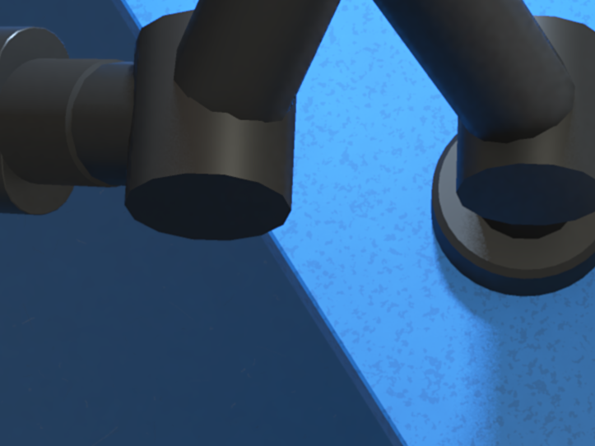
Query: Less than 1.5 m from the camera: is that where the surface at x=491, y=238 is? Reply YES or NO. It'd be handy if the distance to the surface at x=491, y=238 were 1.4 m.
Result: NO.
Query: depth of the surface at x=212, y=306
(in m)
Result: Looks like 2.9 m.
